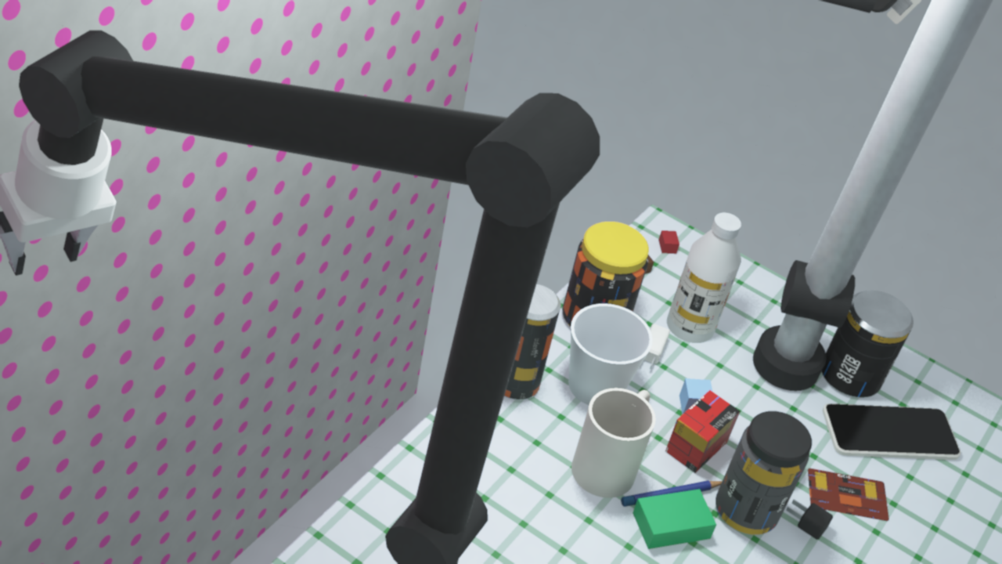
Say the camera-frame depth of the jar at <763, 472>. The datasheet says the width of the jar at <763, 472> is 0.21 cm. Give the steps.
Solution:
0.21 cm can't be right, so I'll go by the picture.
Real span ~ 6.8 cm
Edge pixels: (732, 457), (795, 487)
Span in pixels = sqrt((795 - 732)**2 + (487 - 457)**2) = 70 px
Focal length ~ 1340 px
Distance = focal length * real span / span in pixels = 1340 * 6.8 / 70 = 130.2 cm
